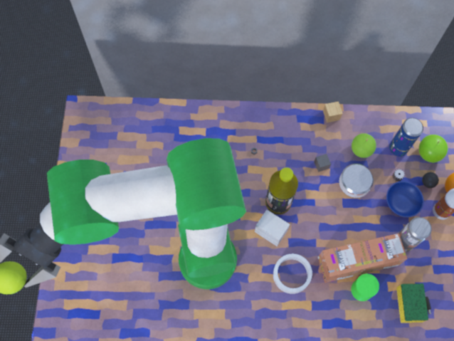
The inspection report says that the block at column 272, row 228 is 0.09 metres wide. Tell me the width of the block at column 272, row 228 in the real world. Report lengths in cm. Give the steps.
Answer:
Actual span ≈ 9.0 cm (given)
There's nothing to calculate: the width is 9.0 cm.
